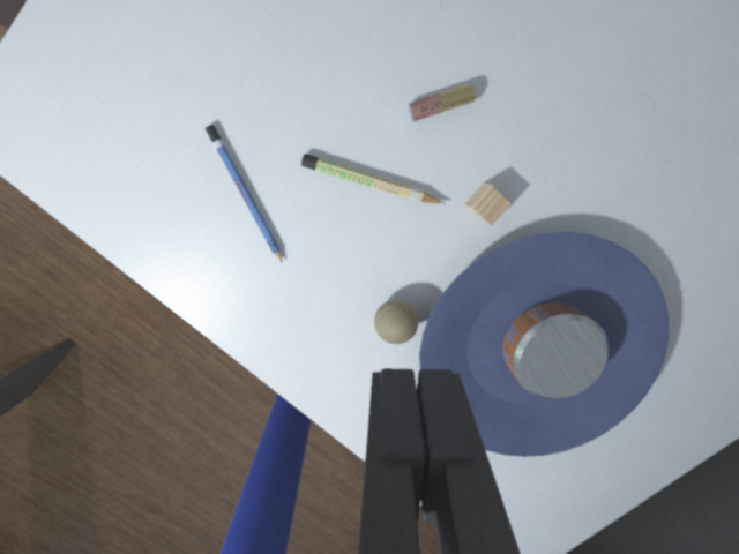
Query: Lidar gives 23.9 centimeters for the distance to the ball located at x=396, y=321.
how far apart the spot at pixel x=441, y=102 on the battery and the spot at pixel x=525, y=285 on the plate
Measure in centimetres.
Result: ~13.3 centimeters
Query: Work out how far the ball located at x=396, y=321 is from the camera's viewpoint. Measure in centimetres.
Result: 23.9 centimeters
